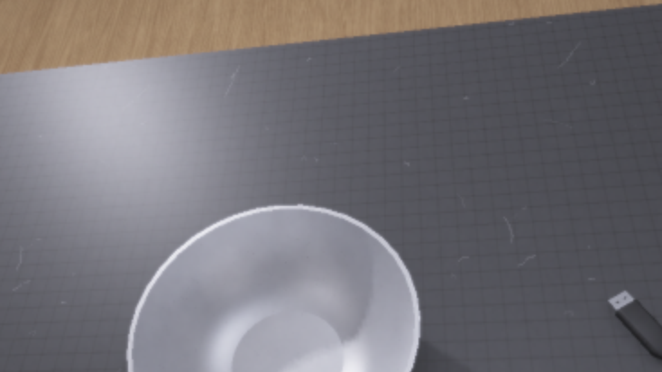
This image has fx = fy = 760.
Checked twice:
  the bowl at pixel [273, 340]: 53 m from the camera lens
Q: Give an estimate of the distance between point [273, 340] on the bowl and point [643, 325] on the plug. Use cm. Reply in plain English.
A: About 24.4 cm, straight-line.
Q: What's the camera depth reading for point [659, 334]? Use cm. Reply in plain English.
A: Around 48.7 cm.
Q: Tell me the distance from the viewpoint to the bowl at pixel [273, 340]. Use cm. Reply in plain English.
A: I think there's been a mix-up: it looks like 53.2 cm, not 53 m.
